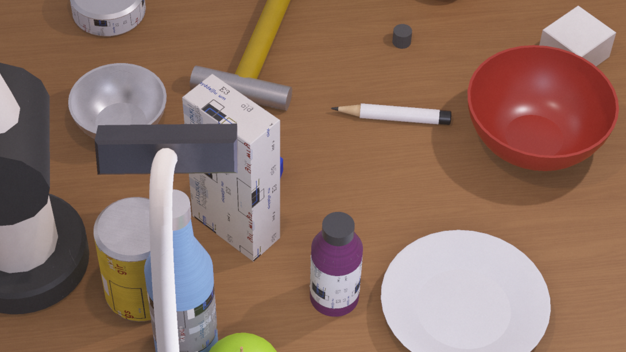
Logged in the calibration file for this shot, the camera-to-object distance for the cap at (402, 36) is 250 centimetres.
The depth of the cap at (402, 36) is 250 centimetres.
